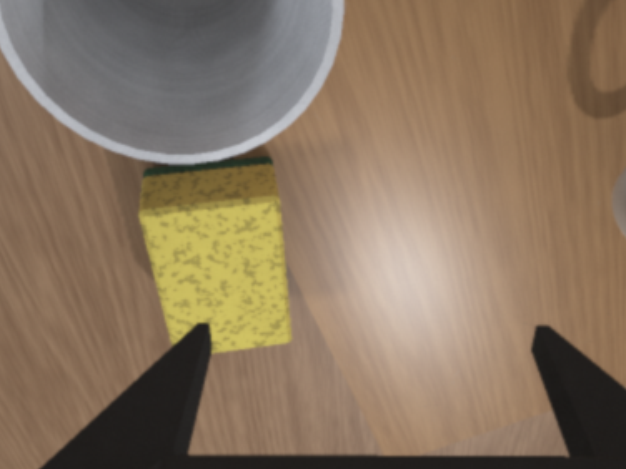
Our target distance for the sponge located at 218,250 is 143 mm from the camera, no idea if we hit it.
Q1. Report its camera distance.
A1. 286 mm

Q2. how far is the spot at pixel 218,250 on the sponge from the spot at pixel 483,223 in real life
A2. 144 mm

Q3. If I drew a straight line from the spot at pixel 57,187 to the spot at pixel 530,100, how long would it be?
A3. 220 mm

